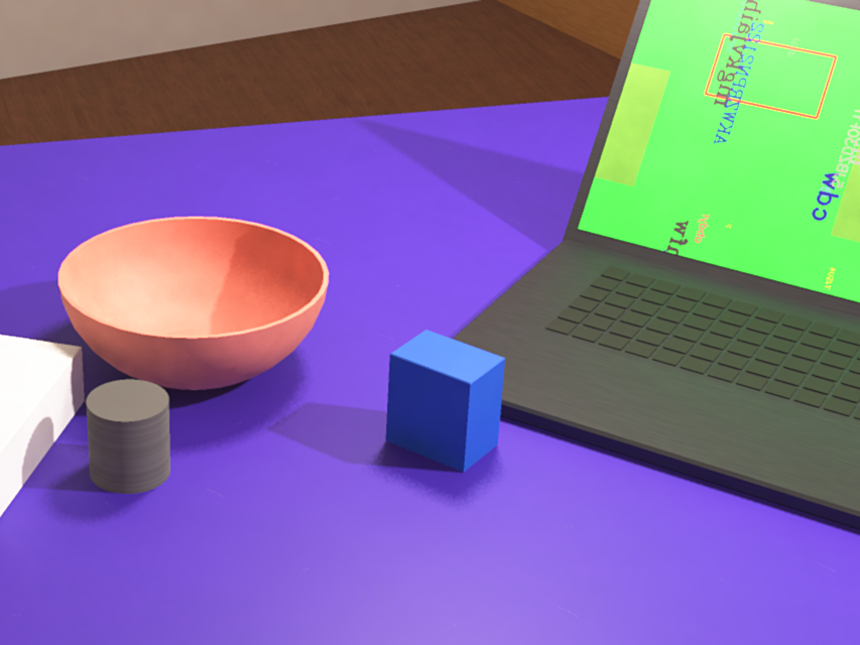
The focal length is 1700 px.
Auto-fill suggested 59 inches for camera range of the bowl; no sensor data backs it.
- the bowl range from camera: 45.4 inches
